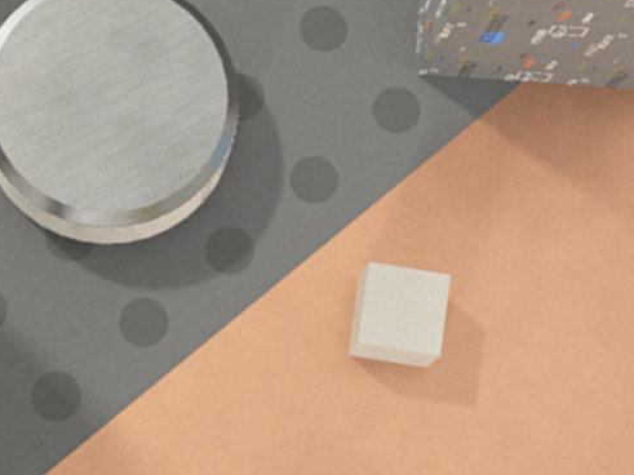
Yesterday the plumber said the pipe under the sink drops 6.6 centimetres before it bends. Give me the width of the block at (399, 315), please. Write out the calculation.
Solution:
Depth ≈ 67.3 cm
Endpoints: (355, 308), (443, 321)
Apparent size = sqrt((443 - 355)^2 + (321 - 308)^2) = 89 px
Focal length ≈ 2080 px
True size = depth * apparent size / focal length = 67.3 * 89 / 2080 = 2.9 cm
